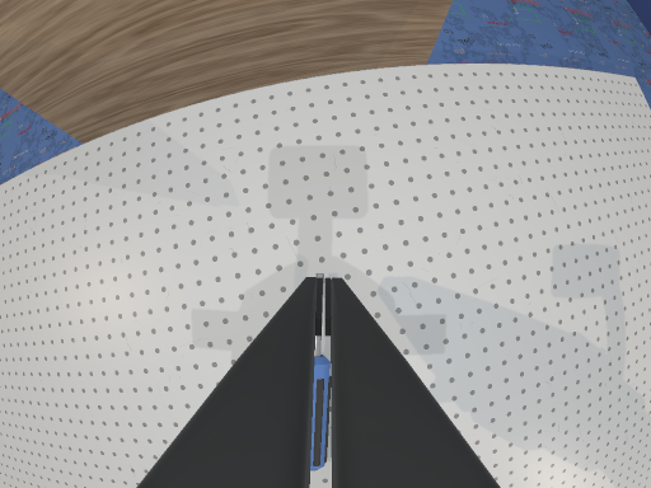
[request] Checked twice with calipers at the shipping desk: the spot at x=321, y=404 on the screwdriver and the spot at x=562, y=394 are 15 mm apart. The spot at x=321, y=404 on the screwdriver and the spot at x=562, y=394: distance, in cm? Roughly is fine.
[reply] About 15 cm, going by the photo. Is 15 mm a typo?
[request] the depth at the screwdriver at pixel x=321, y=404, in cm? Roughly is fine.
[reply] Around 14 cm
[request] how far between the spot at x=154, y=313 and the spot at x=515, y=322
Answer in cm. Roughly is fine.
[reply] Around 20 cm
